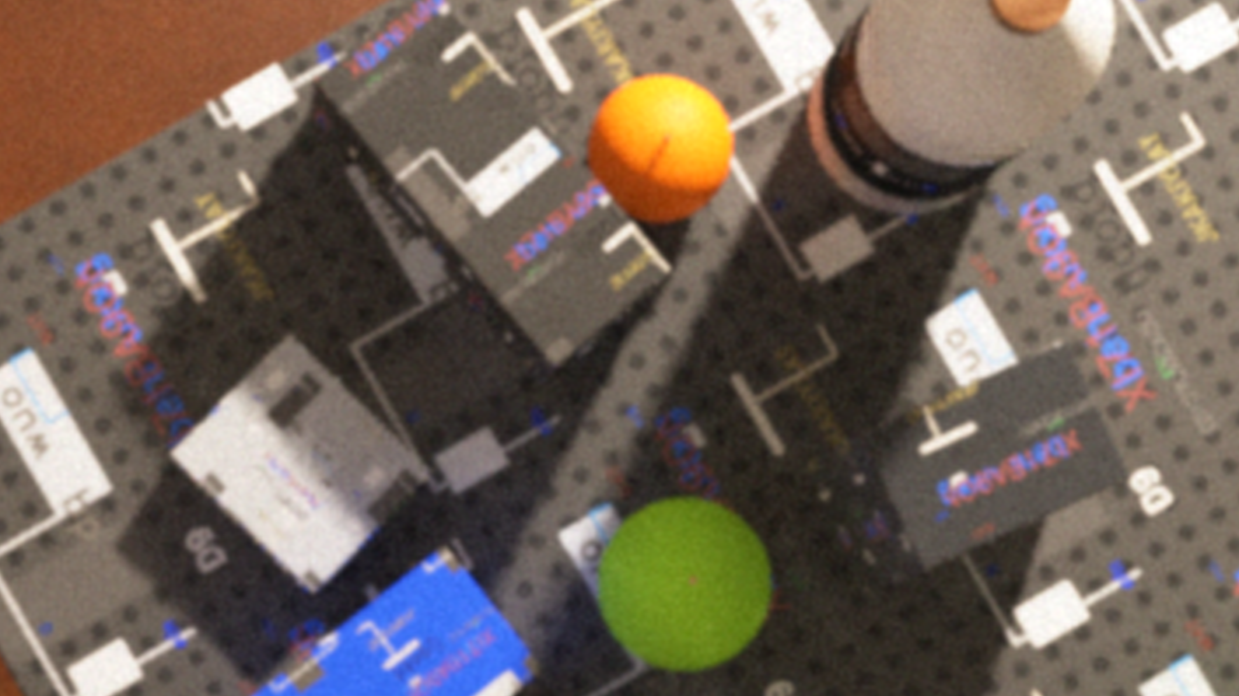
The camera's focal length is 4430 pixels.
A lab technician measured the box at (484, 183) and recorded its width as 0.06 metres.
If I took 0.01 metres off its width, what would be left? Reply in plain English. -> That comes to 0.05 metres.
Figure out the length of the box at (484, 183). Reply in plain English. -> 0.12 metres end to end.
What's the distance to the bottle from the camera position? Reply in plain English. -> The camera is 1.29 metres from the bottle.
